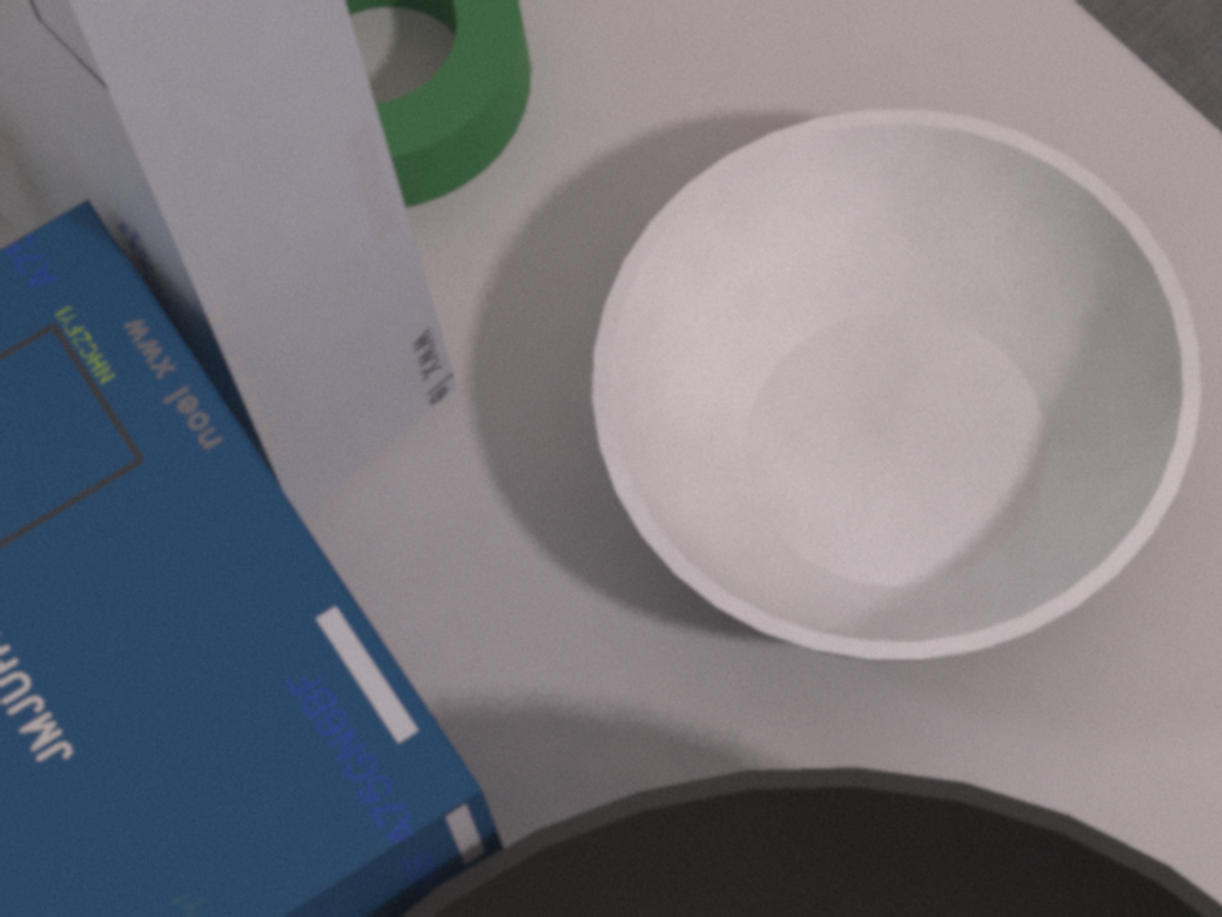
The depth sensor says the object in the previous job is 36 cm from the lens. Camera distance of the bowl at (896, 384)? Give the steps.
Actual size ≈ 10.1 cm
Endpoints: (592, 384), (1200, 384)
Apparent size = 1200 - 592 = 608 px
Focal length ≈ 3240 px
Distance from the camera = focal length × actual size / apparent size = 3240 × 10.1 / 608 = 53.8 cm
